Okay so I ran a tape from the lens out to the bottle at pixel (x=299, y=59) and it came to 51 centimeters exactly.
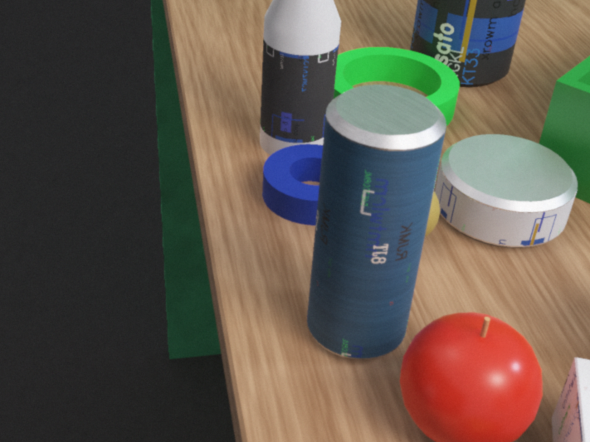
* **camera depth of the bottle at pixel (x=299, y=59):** 51 centimeters.
